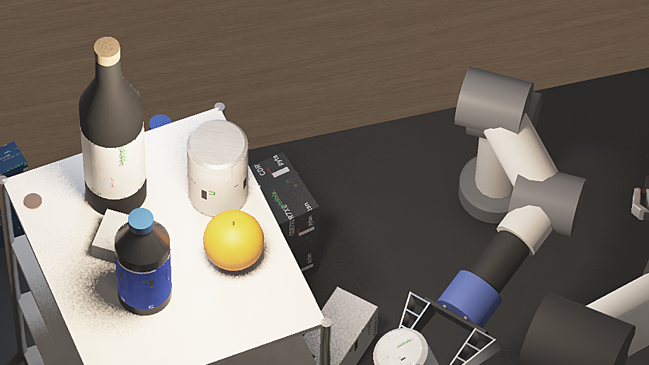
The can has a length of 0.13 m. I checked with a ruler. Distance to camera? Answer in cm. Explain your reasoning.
Physical span ≈ 13.0 cm (from the question)
Edge pixels: (217, 119), (217, 213)
Span in the image = 213 - 119 = 94 px
Focal length ≈ 3230 px
Depth = focal length × physical span / span in the image = 3230 × 13.0 / 94 = 446.7 cm
